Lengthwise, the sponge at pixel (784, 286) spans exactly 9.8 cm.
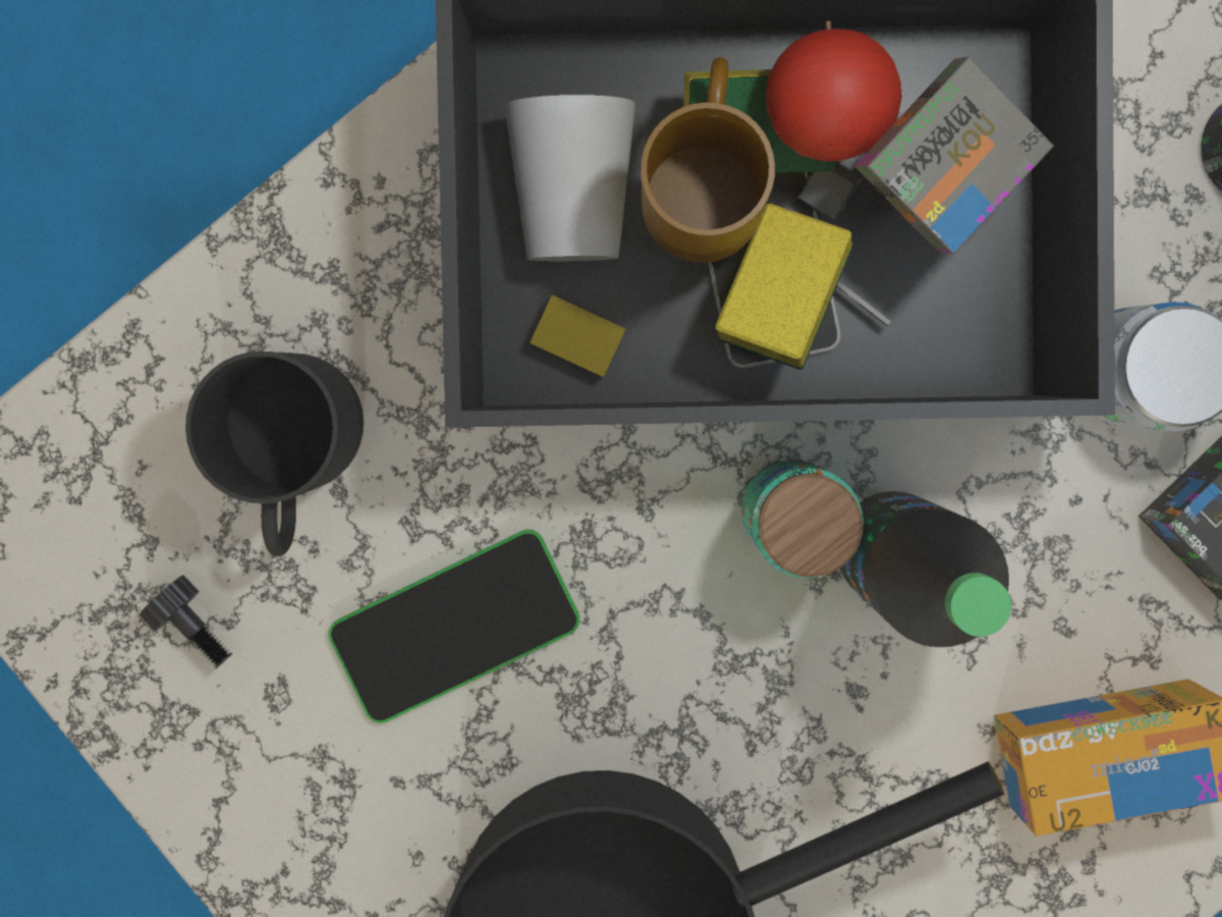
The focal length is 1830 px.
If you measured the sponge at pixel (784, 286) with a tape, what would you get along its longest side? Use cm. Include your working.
Physical size ≈ 9.8 cm (as stated)
Answer: 9.8 cm
